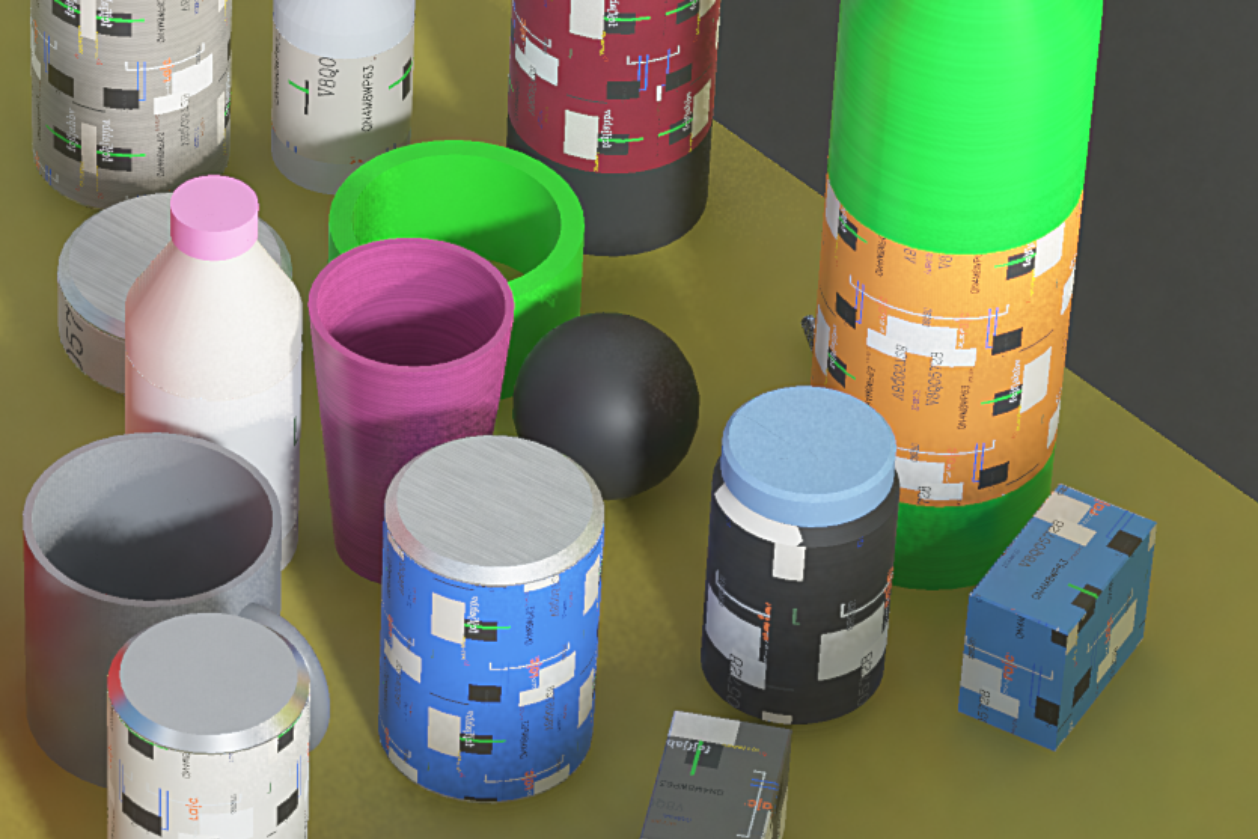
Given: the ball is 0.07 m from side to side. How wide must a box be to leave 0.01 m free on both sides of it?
0.09 m
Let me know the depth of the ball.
2.87 m
